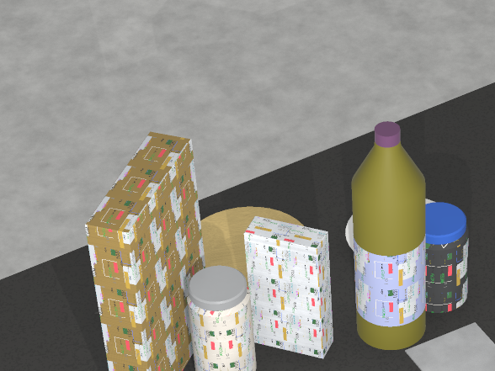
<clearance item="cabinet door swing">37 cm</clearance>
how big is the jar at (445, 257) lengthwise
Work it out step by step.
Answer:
Depth ≈ 232.1 cm
Endpoints: (447, 203), (447, 311)
Span in the image = 311 − 203 = 108 px
Focal length ≈ 1830 px
Physical span = depth × span in the image / focal length = 232.1 × 108 / 1830 = 13.7 cm
